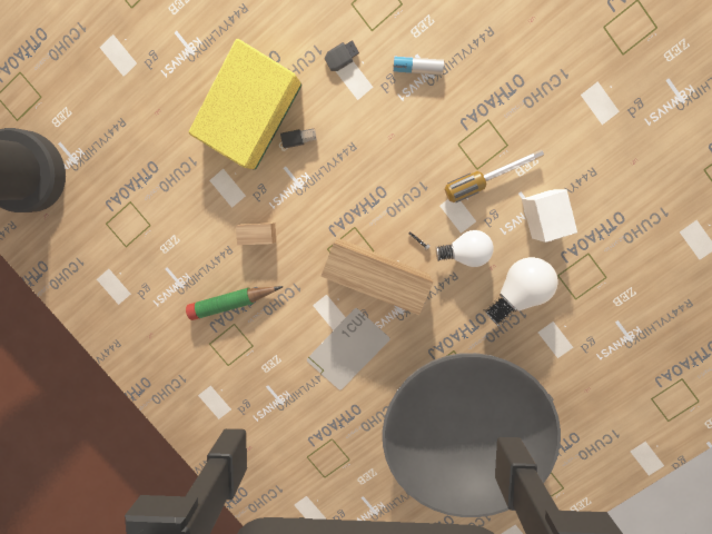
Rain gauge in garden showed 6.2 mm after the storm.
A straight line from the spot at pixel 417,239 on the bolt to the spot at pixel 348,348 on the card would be 146 mm long.
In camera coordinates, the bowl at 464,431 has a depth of 517 mm.
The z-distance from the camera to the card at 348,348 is 513 mm.
